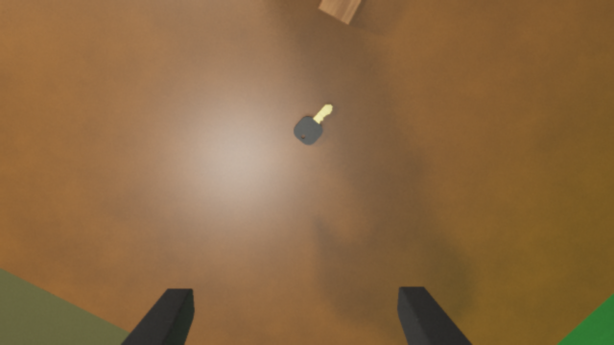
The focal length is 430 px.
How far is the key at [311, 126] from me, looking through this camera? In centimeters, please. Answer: 38.9
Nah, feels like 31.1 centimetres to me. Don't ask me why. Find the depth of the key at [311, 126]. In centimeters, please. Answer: 38.9
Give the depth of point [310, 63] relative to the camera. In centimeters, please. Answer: 37.3
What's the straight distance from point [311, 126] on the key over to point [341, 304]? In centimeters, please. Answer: 20.2
